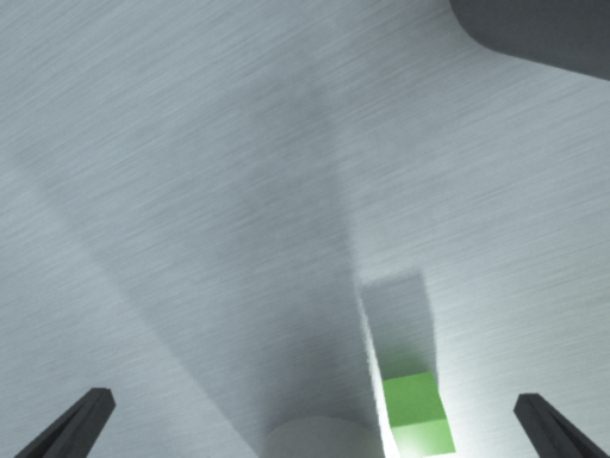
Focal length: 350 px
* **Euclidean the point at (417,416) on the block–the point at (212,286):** 9 centimeters
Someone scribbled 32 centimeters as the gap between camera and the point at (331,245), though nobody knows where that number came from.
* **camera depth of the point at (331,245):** 12 centimeters
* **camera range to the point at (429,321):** 13.3 centimeters
